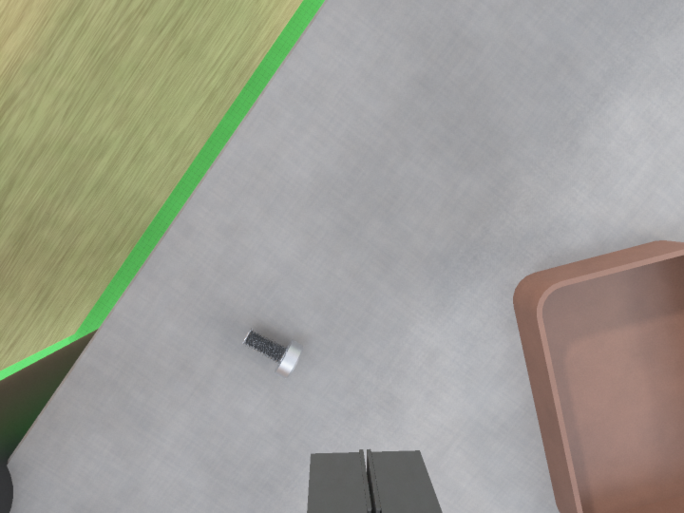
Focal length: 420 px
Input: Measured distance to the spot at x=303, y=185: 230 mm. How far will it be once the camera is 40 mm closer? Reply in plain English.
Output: That comes to 190 mm.
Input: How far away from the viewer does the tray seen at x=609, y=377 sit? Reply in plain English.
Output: The camera is 245 mm from the tray seen at x=609, y=377.
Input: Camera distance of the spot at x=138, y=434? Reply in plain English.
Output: It's 244 mm away.
